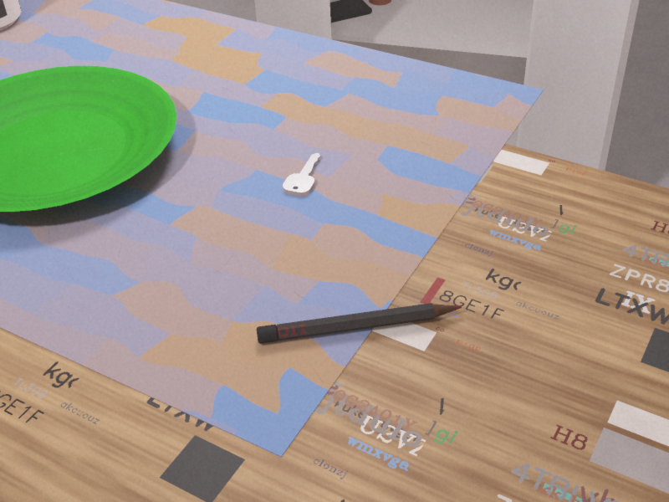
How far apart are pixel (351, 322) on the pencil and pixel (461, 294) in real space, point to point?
roughly 7.4 centimetres
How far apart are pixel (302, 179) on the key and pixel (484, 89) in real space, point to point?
roughly 18.7 centimetres
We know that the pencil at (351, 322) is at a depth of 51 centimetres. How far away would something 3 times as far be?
153 centimetres
